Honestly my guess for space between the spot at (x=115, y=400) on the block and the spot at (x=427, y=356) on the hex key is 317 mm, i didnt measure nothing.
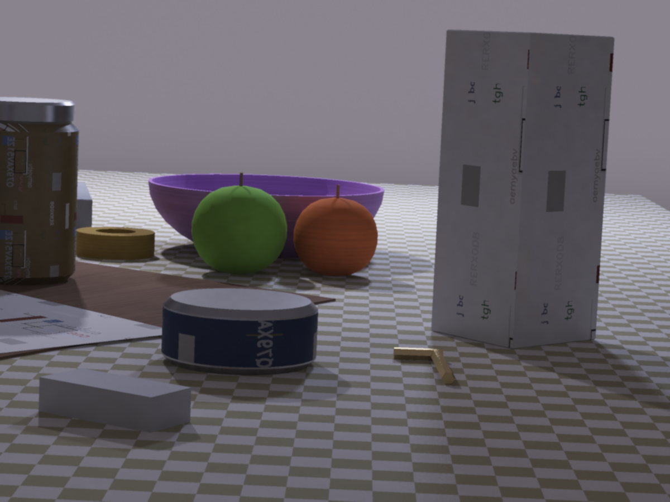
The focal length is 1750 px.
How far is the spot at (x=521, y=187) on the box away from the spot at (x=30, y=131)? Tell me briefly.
Close to 352 mm.

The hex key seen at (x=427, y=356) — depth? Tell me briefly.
987 mm or so.

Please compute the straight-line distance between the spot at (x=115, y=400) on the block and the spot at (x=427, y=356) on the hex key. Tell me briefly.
About 248 mm, straight-line.

